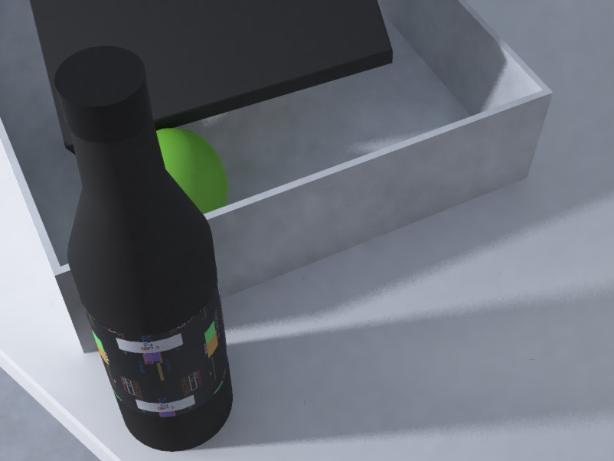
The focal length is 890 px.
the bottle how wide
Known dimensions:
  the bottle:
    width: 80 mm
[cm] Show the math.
Real size ≈ 8.0 cm (given)
No estimate is needed, so the answer is 8.0 cm.
